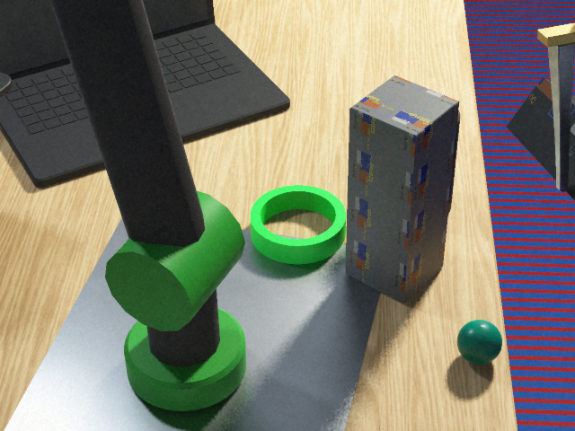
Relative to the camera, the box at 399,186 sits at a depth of 99.3 cm.
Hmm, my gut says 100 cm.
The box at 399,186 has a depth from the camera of 99.3 cm.
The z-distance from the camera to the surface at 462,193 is 120.3 cm.
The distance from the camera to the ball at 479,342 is 98.7 cm.
